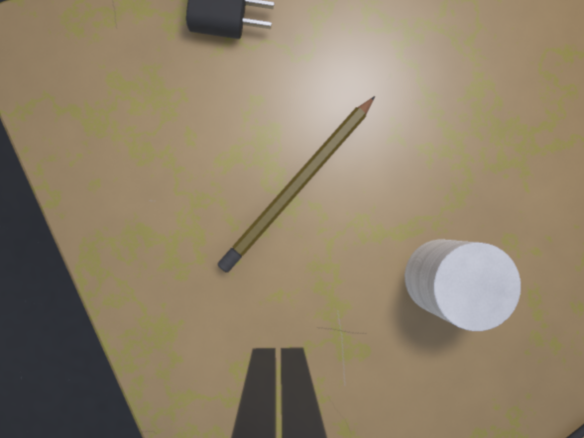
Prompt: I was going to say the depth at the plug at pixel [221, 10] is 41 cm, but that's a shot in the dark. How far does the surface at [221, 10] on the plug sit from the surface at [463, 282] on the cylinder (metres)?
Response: 0.213 metres.

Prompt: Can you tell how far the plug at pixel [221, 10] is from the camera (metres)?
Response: 0.295 metres.

